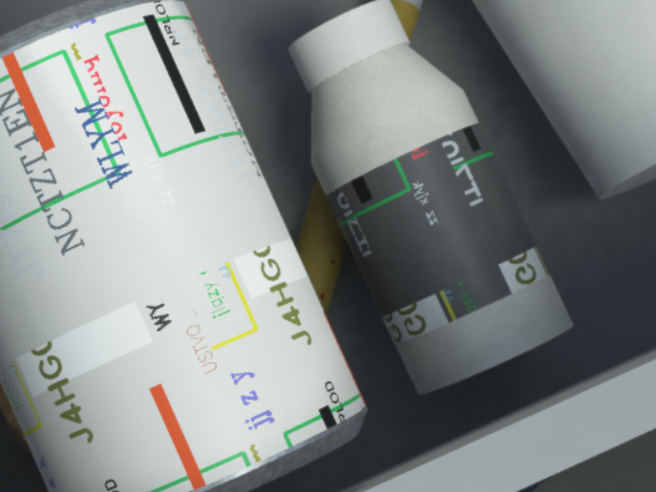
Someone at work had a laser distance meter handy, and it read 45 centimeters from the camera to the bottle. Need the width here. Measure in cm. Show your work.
Distance from the camera = 45.0 cm (your figure)
Edge pixels: (340, 226), (493, 155)
Size in the image = √((493 - 340)² + (226 - 155)²) = 169 px
Focal length ≈ 1860 px
Real size = distance from the camera · size in the image / focal length = 45.0 · 169 / 1860 = 4.1 cm
